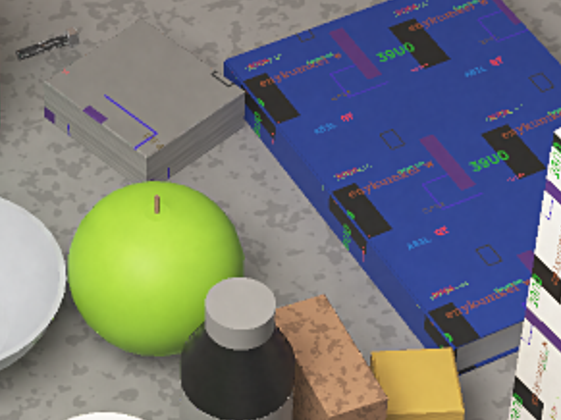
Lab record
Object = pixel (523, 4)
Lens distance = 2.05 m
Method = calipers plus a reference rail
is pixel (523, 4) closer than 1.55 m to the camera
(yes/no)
no
